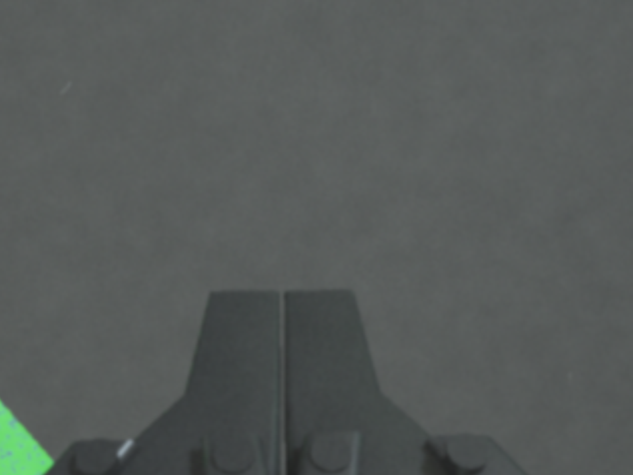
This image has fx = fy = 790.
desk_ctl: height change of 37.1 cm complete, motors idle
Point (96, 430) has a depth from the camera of 35 cm.
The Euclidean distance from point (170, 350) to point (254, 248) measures 5.8 cm.
